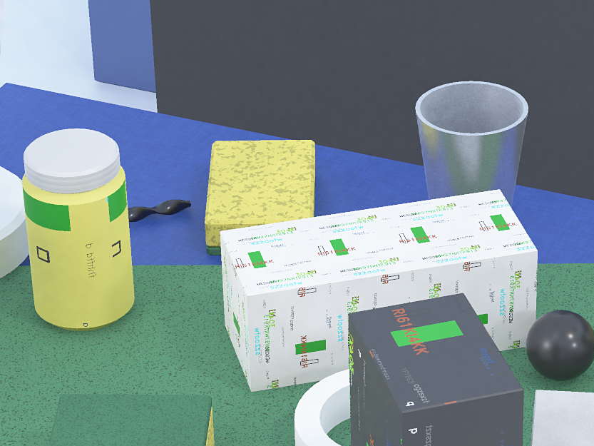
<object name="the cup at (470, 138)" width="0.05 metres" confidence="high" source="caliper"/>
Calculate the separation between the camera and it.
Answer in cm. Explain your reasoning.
Actual span ≈ 5.0 cm (given)
Edge pixels: (419, 137), (521, 146)
Span in the image = sqrt((521 - 419)^2 + (146 - 137)^2) = 102 px
Focal length ≈ 2470 px
Depth = focal length * actual span / span in the image = 2470 * 5.0 / 102 = 121.1 cm
